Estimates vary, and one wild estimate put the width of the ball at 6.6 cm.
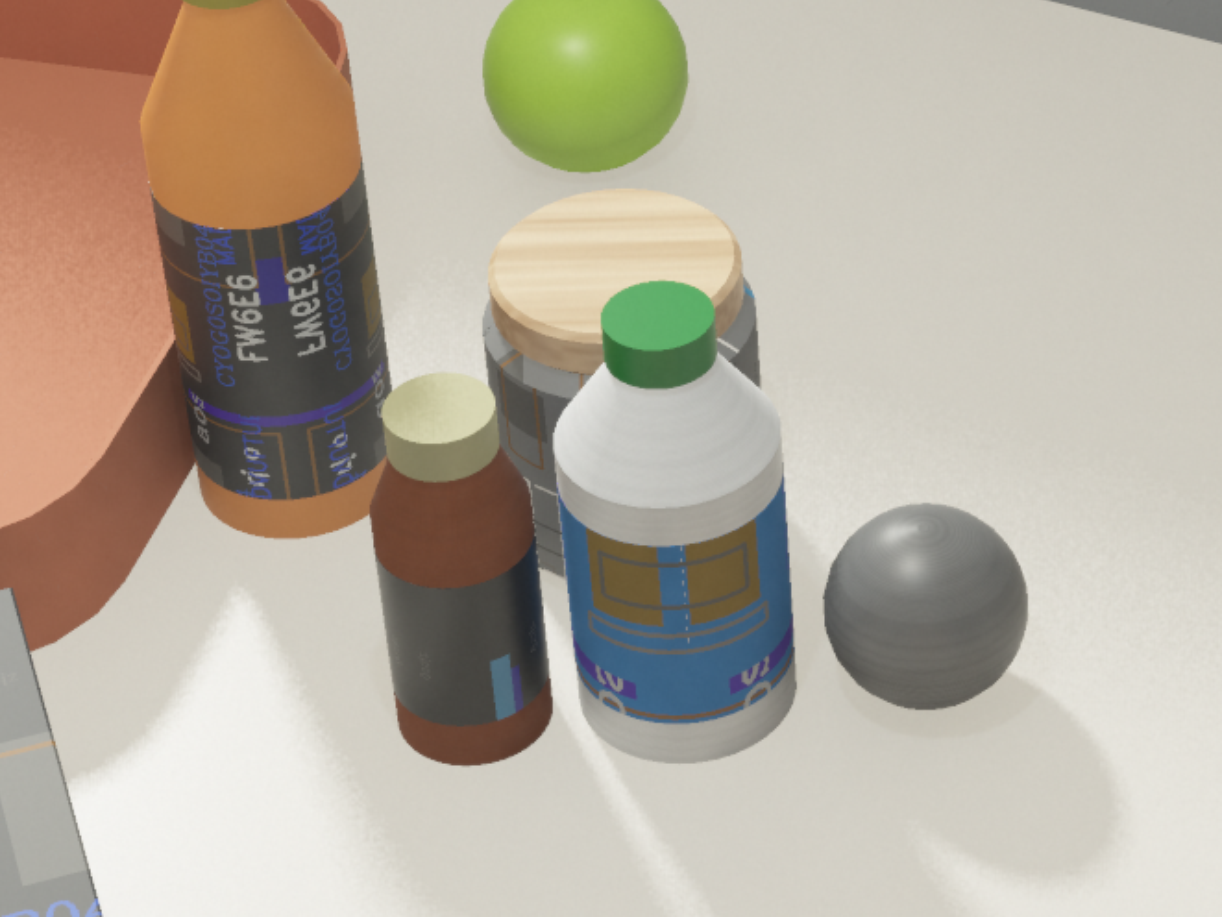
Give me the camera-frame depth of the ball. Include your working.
Physical size ≈ 5.5 cm
Opposite edges: (825, 606), (1026, 606)
Size in the image = 1026 - 825 = 201 px
Focal length ≈ 4290 px
Distance from the camera = focal length * physical size / size in the image = 4290 * 5.5 / 201 = 117.4 cm
